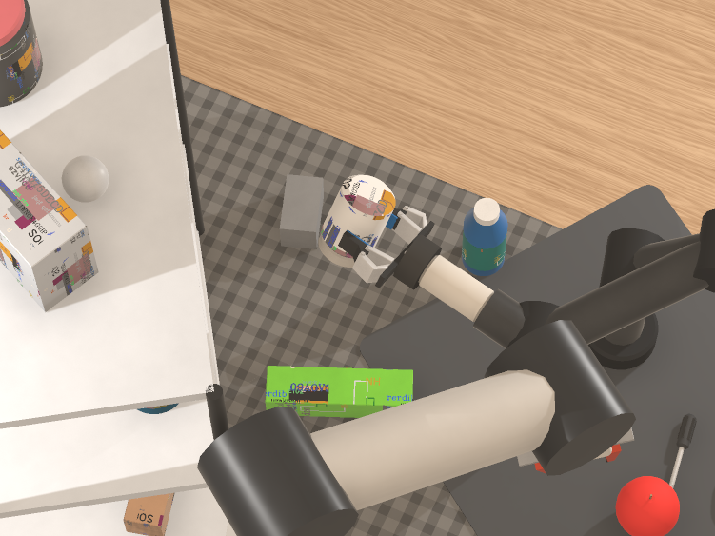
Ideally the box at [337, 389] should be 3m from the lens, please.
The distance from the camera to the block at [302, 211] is 3m.
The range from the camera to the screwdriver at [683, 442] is 2.9m.
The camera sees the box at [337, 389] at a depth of 2.9m.
